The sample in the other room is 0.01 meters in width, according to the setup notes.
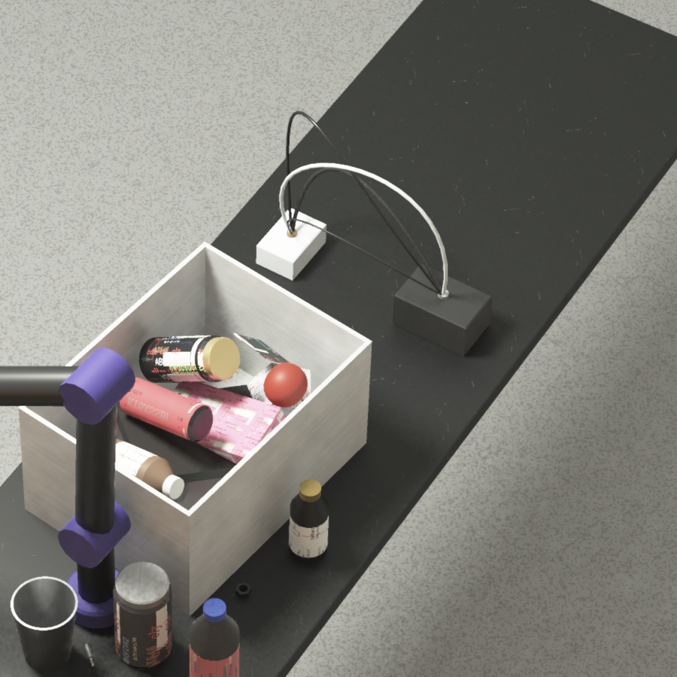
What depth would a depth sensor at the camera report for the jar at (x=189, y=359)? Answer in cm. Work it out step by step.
Actual size ~ 6.4 cm
Endpoints: (188, 336), (190, 382)
Size in the image = sqrt((190 - 188)**2 + (382 - 336)**2) = 46 px
Focal length ~ 3370 px
Depth = focal length * actual size / size in the image = 3370 * 6.4 / 46 = 468.9 cm
